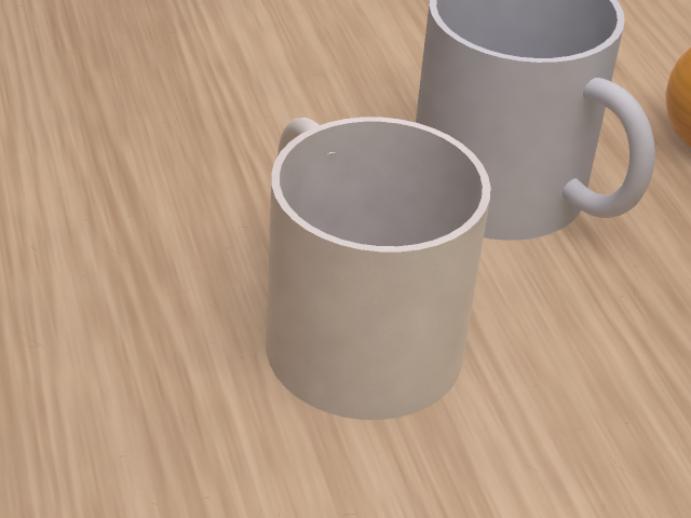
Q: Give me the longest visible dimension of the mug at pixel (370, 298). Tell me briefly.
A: 0.117 meters.
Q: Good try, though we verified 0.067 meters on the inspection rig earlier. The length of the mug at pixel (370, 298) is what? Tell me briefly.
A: 0.067 meters.
